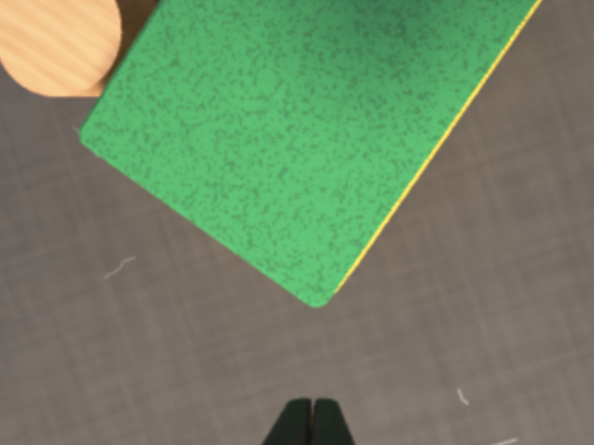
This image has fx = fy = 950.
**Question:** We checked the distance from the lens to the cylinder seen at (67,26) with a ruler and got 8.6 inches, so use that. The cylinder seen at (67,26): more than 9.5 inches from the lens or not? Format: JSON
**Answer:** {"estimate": false}

